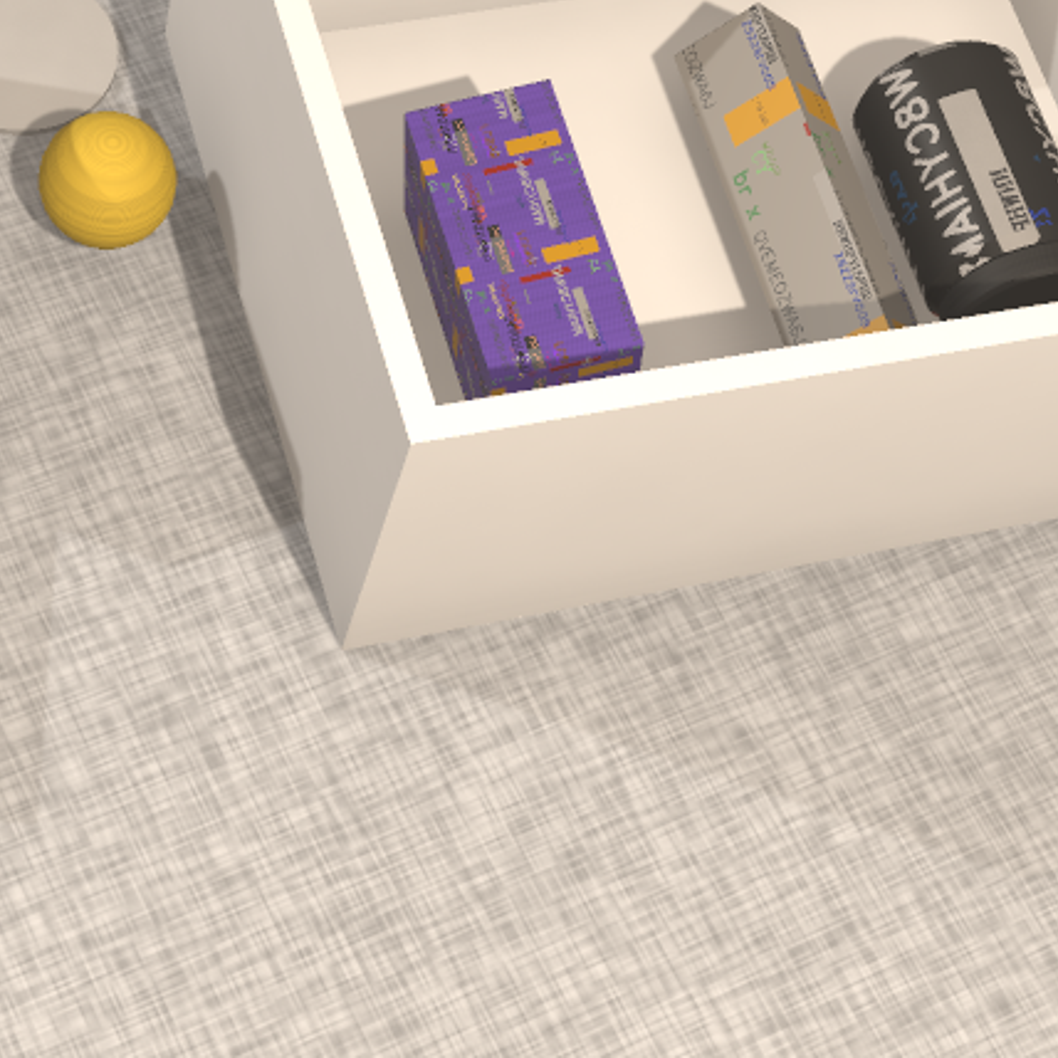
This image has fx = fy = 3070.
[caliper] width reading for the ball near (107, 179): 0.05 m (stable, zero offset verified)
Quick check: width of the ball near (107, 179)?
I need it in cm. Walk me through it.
Physical span ≈ 5.0 cm (as stated)
So the width is 5.0 cm.
